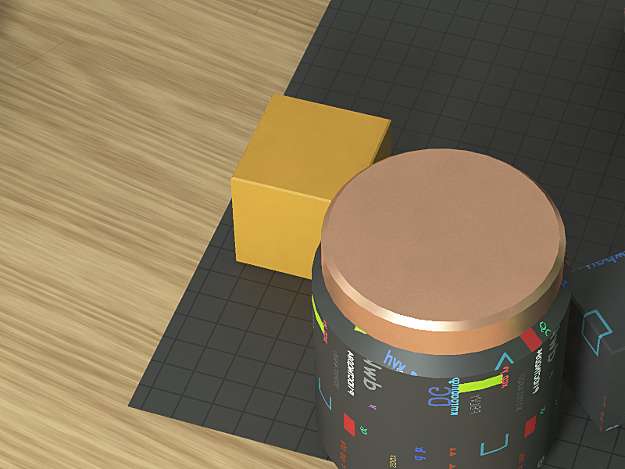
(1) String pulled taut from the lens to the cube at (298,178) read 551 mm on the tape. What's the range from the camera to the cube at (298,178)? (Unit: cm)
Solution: 55.1
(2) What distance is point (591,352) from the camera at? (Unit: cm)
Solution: 52.4
